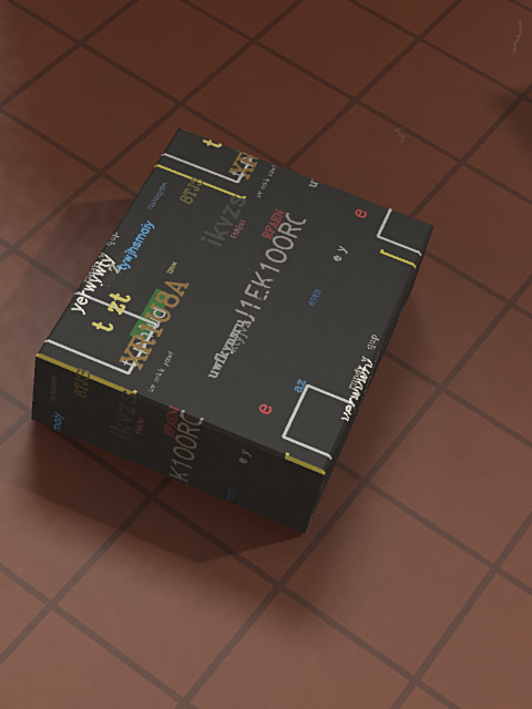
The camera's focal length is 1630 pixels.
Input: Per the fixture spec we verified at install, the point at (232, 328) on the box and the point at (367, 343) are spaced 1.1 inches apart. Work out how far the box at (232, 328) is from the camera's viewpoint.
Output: Approx. 13.1 inches
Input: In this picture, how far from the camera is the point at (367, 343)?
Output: Approx. 13.2 inches
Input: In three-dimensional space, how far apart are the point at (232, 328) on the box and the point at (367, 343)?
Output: 1.1 inches
